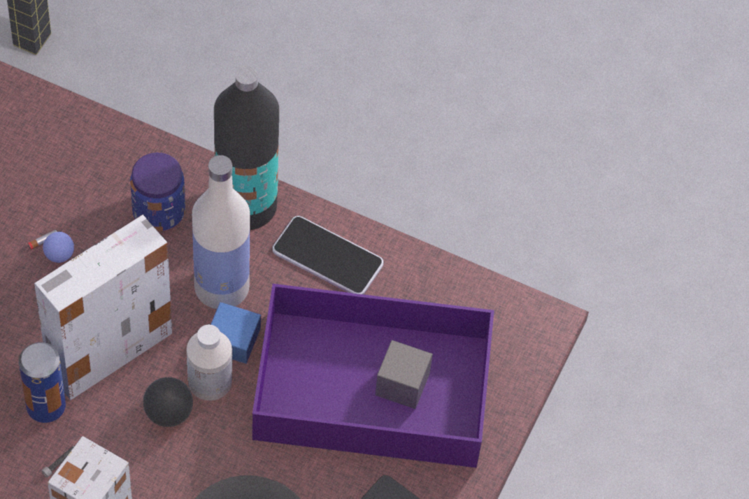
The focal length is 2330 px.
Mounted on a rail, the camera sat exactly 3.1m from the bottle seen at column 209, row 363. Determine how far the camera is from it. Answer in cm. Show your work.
Distance = 310.0 cm (given)
There's nothing to calculate: the depth is 310.0 cm.
